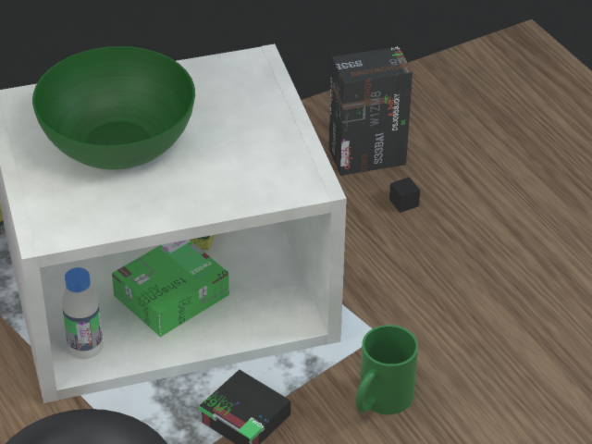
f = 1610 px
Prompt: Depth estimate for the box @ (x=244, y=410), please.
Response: 1.93 metres.

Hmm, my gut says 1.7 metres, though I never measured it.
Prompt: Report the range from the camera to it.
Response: 1.93 metres.

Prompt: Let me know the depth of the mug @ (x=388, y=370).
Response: 1.91 metres.

